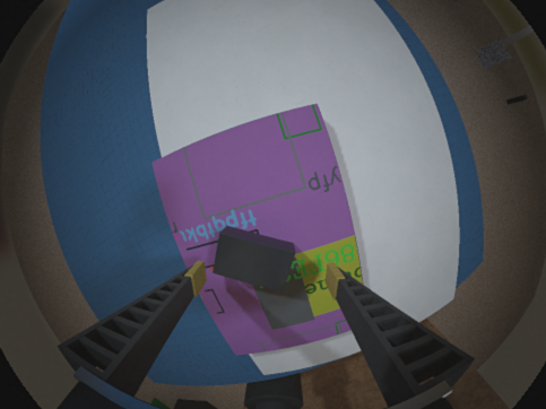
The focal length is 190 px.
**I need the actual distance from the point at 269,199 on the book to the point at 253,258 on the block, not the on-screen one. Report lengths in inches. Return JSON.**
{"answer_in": 1.7}

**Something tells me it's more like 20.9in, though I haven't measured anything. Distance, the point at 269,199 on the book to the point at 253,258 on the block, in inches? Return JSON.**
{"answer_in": 1.7}

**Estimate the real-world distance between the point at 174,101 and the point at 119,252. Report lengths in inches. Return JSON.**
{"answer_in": 6.9}

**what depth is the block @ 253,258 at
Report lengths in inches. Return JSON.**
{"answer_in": 4.9}

